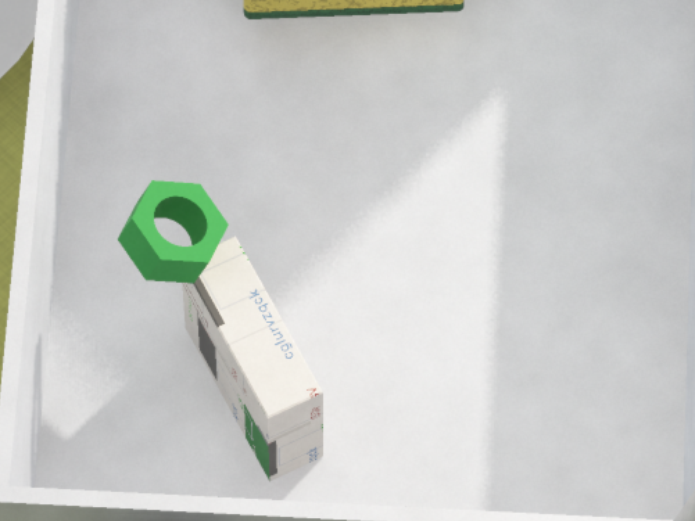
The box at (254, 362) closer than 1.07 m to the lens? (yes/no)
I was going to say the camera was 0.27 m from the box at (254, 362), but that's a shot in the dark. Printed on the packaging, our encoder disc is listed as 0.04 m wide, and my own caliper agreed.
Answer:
no
